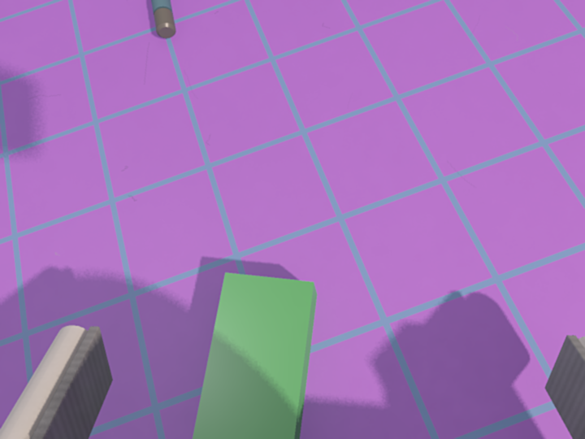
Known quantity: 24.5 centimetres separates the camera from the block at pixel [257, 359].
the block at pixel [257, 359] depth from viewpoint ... 24.5 centimetres.
